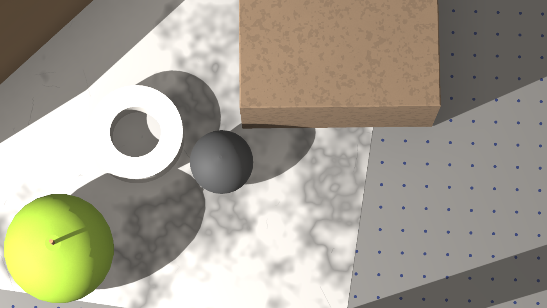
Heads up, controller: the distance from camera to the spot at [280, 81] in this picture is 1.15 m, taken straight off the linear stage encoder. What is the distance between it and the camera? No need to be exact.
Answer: 1.15 m
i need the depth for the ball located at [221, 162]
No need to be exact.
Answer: 1.18 m
